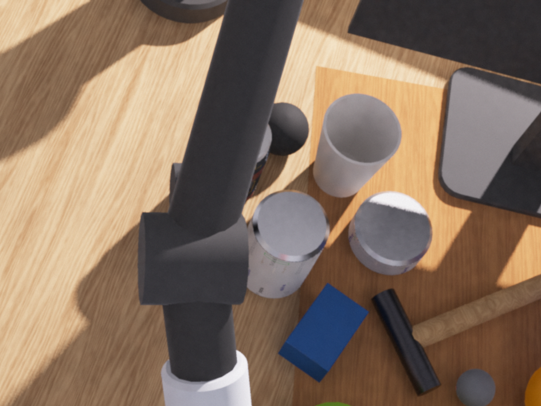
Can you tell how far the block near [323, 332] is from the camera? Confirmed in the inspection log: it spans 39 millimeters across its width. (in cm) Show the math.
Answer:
Actual size = 3.9 cm, as given
Edges: (302, 317), (344, 347)
Size in the image = √((344 − 302)² + (347 − 317)²) = 52 px
Focal length ≈ 1130 px
Distance = focal length × actual size / size in the image = 1130 × 3.9 / 52 = 84.8 cm
